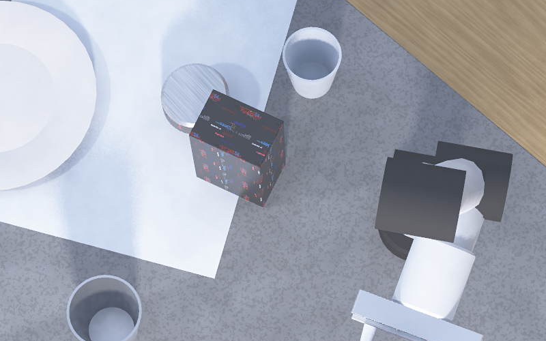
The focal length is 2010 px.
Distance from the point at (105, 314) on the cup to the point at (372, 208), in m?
About 0.35m, straight-line.
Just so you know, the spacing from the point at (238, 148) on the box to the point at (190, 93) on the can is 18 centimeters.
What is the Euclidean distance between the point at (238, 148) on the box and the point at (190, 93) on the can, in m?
The answer is 0.18m.
